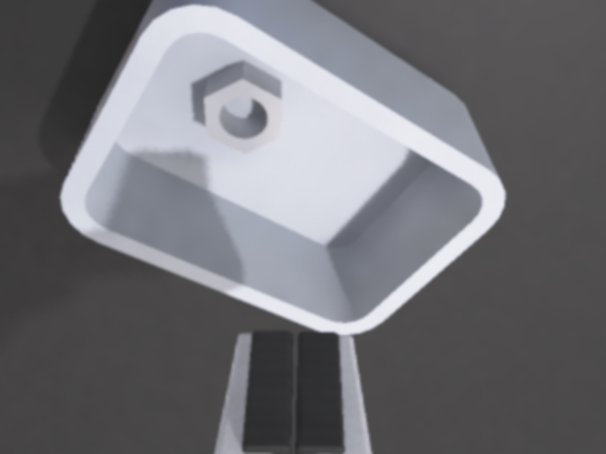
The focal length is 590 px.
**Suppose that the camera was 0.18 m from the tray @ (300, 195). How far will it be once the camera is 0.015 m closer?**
It works out to 0.165 m.

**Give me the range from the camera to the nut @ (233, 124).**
That's 0.157 m.

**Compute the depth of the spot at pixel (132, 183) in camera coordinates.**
0.161 m from the camera.

